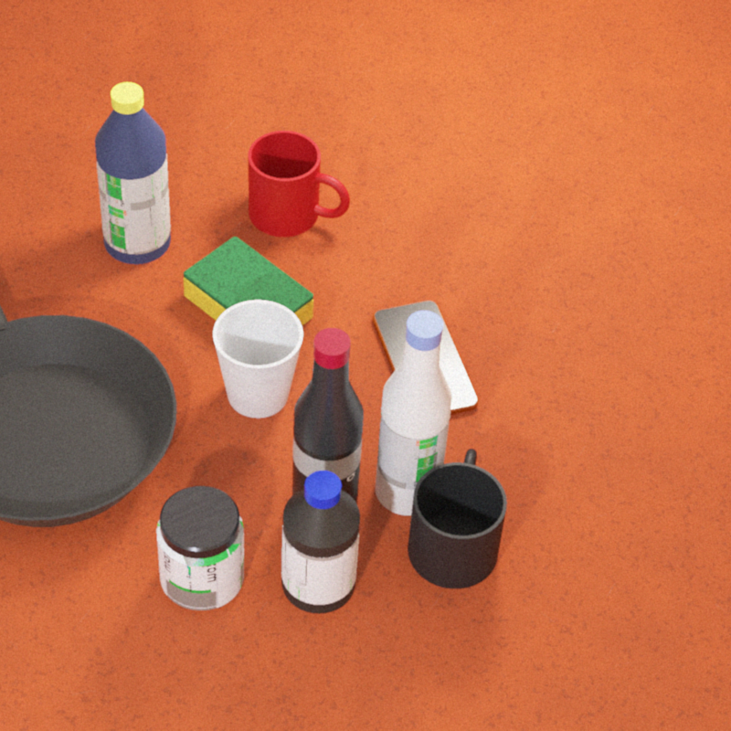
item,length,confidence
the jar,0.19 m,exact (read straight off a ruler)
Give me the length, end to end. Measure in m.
0.19 m
